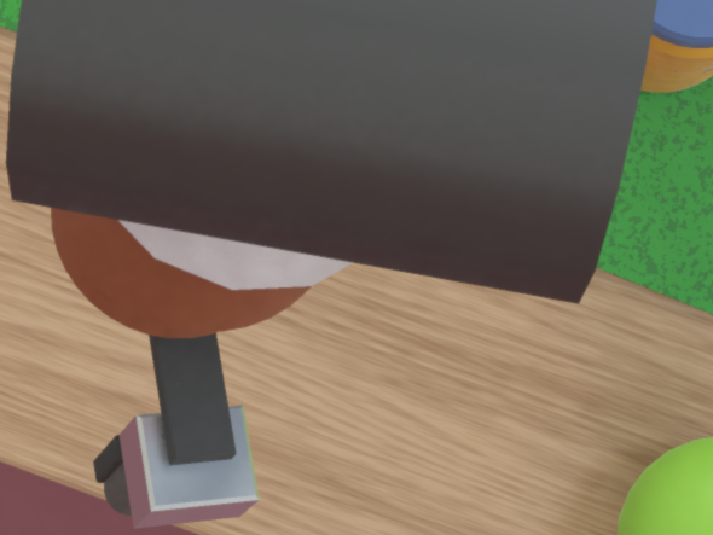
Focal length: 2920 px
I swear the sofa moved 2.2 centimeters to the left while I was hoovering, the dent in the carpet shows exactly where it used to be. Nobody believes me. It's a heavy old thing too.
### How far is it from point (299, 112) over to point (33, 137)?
~5.2 centimeters.

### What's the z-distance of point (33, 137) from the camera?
~54.6 centimeters.

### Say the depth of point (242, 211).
~55.6 centimeters.

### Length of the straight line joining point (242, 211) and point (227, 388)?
~57.6 centimeters.

